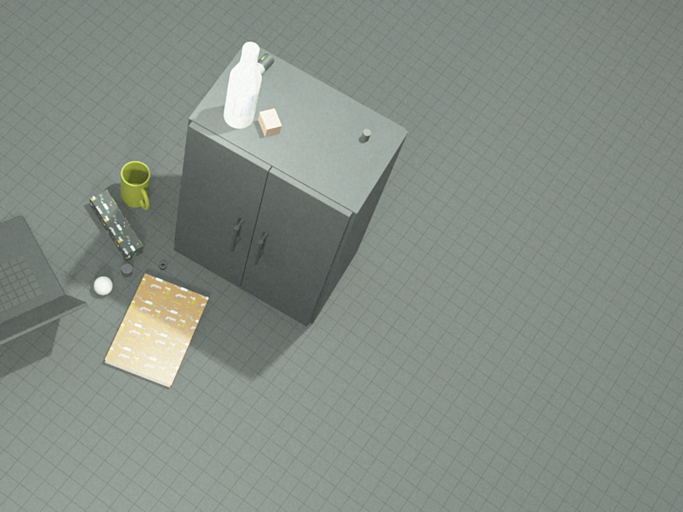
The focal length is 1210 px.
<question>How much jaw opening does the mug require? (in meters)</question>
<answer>0.07</answer>
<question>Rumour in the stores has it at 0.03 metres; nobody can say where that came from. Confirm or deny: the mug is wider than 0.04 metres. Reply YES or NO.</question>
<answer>YES</answer>
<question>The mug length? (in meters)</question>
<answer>0.11</answer>
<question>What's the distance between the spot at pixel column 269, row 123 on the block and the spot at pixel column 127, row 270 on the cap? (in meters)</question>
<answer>0.64</answer>
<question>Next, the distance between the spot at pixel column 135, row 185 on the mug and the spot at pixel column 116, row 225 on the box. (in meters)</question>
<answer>0.14</answer>
